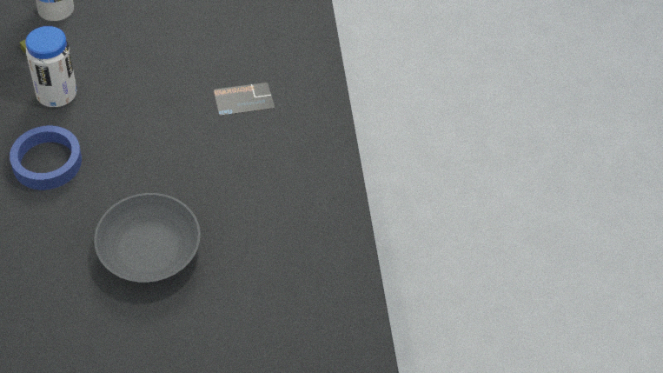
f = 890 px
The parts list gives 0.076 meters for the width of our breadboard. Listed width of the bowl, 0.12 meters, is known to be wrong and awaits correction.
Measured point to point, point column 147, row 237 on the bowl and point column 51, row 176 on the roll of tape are 0.16 meters apart.
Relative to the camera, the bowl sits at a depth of 1.2 meters.
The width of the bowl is 0.14 meters.
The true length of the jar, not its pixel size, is 0.12 meters.
